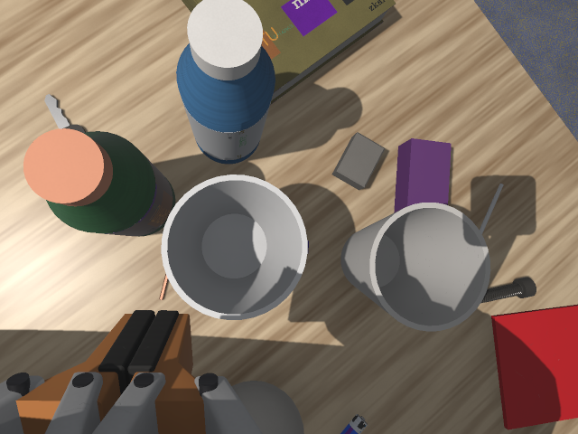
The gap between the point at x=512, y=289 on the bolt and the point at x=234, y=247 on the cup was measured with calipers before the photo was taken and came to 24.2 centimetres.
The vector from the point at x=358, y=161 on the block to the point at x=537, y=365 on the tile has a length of 24.1 centimetres.
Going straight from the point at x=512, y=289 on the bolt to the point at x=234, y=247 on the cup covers 24.2 centimetres.
